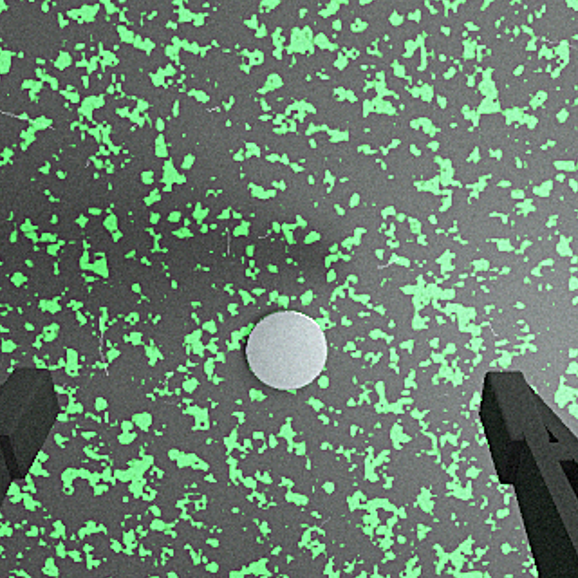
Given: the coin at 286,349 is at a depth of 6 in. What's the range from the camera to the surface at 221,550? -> 6.5 in
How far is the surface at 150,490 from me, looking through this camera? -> 6.4 in
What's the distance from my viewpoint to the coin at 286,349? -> 6 in
